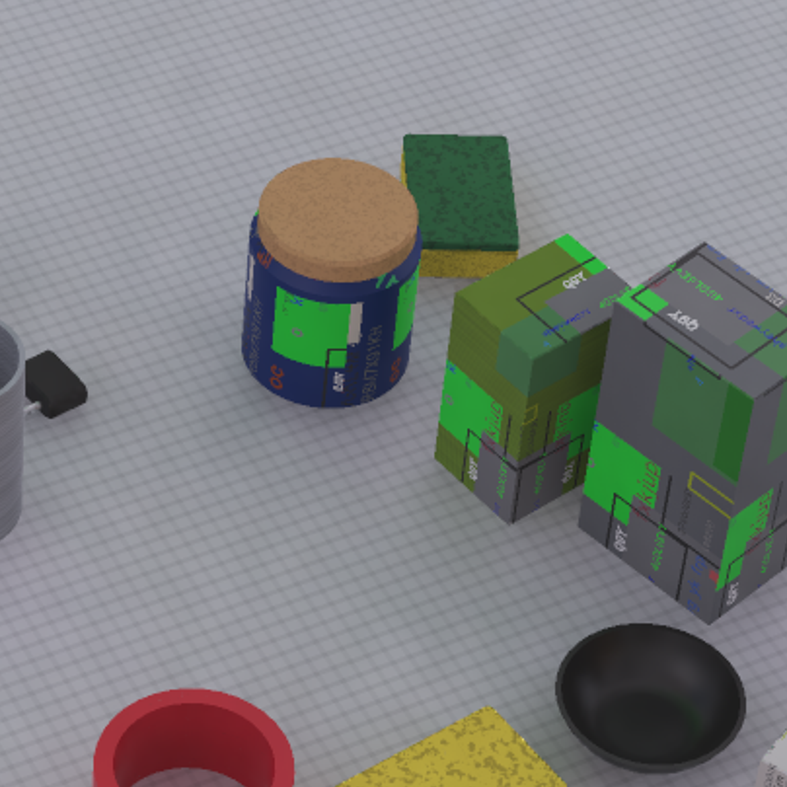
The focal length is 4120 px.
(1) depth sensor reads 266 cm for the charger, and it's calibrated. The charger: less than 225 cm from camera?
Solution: No.
